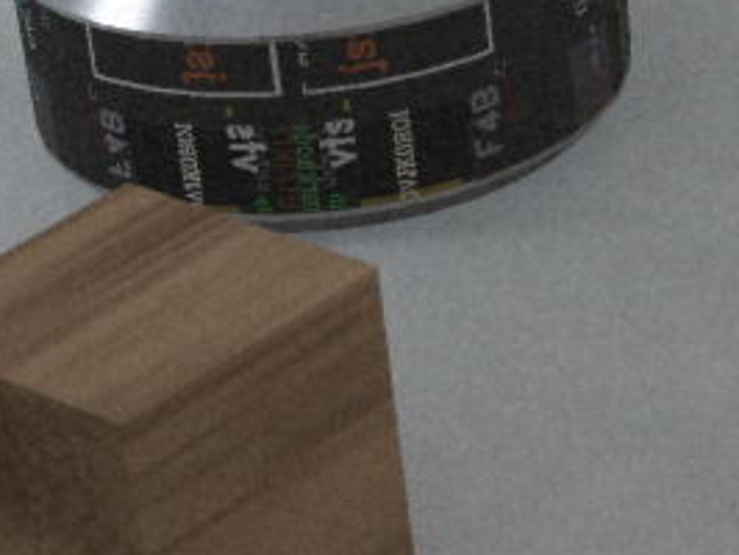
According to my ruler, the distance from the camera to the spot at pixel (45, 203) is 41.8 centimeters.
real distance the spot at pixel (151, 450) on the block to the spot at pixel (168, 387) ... 0.6 centimeters.
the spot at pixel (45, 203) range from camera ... 41.8 centimeters.
